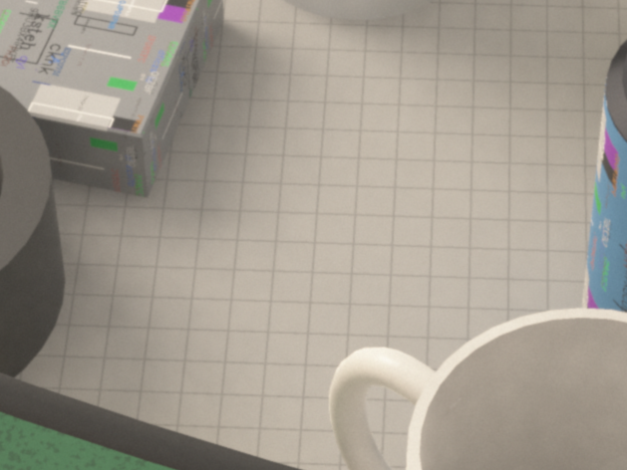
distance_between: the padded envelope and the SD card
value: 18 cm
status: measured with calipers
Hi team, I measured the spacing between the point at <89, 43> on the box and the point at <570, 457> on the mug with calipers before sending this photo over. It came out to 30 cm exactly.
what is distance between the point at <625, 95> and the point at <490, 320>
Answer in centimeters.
Around 17.6 centimeters
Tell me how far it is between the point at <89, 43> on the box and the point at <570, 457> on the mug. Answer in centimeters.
30 centimeters
